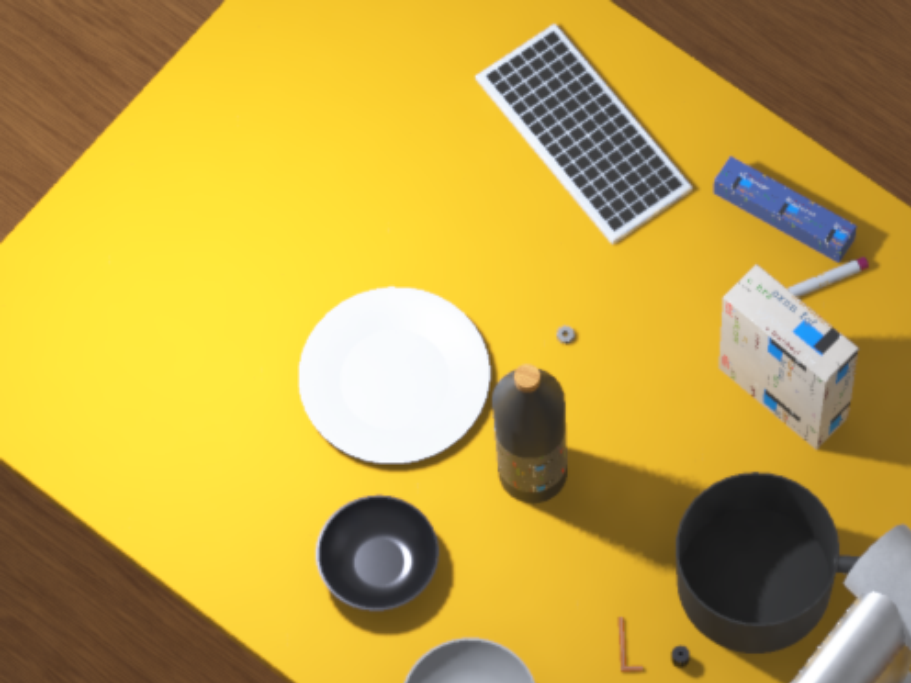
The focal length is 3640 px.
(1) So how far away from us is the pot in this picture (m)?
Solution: 4.55 meters
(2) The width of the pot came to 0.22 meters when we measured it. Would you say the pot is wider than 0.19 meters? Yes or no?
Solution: yes
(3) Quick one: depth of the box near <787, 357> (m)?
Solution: 4.53 meters
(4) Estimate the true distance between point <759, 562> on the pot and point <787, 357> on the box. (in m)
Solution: 0.29 meters
